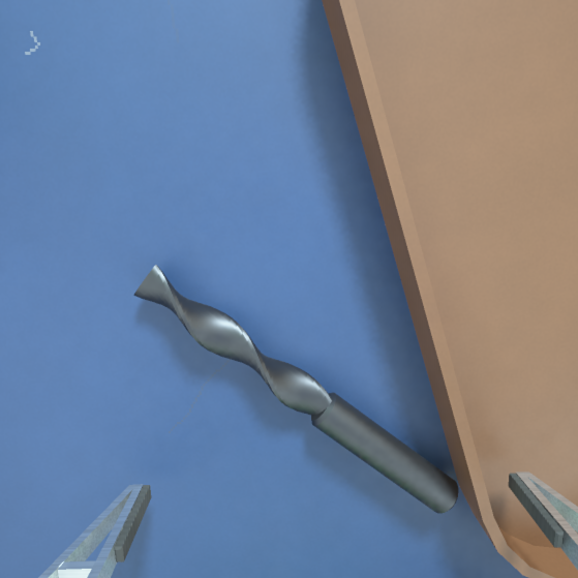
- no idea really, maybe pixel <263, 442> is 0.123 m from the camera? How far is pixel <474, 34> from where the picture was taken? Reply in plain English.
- It's 0.108 m away.
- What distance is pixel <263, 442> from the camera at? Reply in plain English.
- Estimated at 0.13 m.
